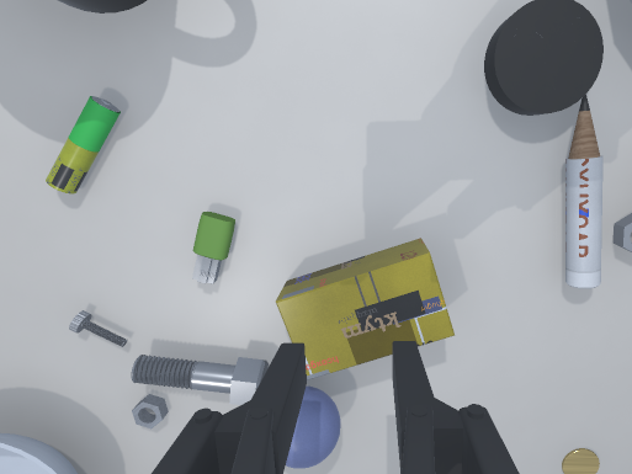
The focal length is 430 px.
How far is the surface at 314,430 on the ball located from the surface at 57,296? 0.165 m
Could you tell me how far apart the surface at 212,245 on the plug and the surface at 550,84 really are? 0.188 m
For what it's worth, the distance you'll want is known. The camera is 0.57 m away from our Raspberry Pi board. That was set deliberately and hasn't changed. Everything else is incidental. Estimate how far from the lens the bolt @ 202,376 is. 0.246 m
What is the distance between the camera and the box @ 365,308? 0.211 m
